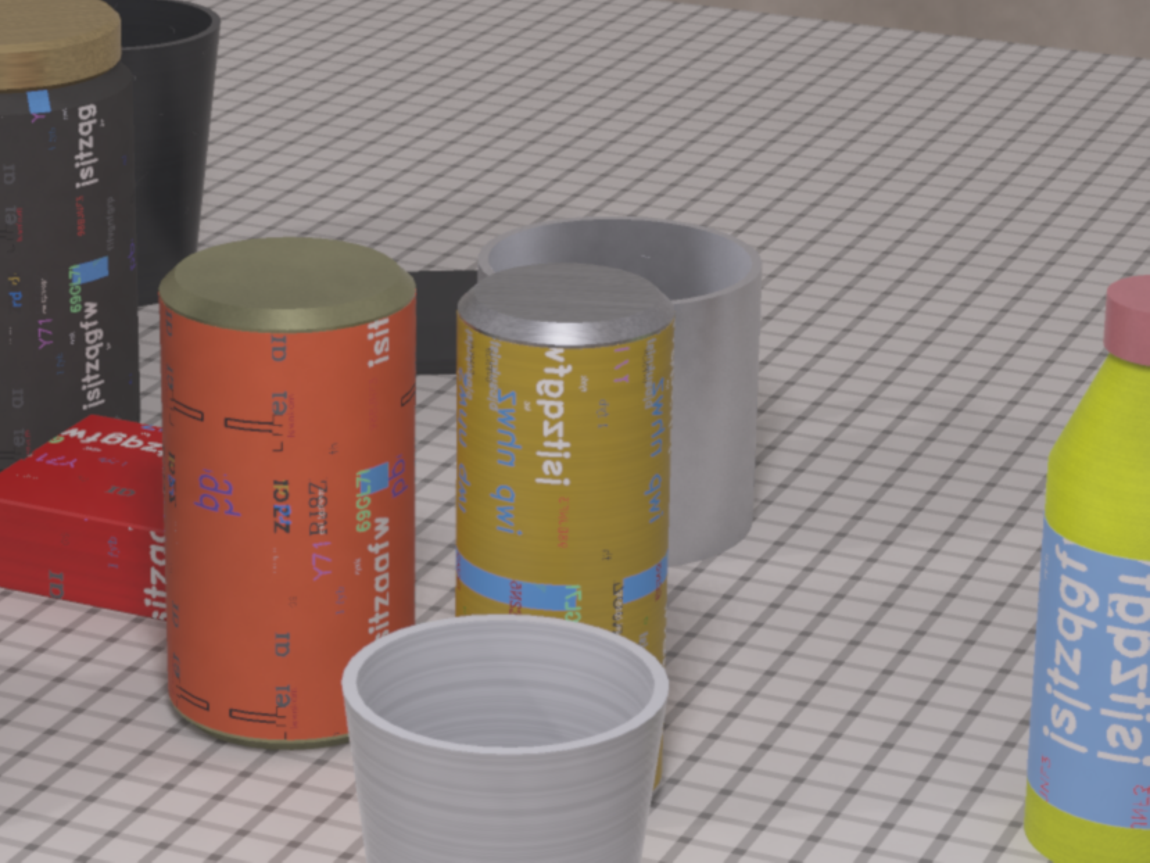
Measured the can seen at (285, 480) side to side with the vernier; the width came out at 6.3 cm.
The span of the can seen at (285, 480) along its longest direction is 13 cm.
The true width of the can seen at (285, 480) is 6.3 cm.
